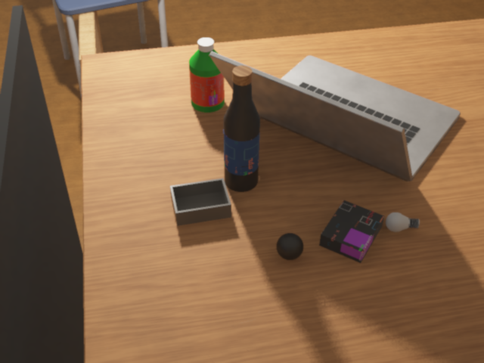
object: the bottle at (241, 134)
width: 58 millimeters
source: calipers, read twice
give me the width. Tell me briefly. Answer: Based on your figure, 58 millimeters.
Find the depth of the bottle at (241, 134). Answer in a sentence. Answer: That's 1058 millimeters.
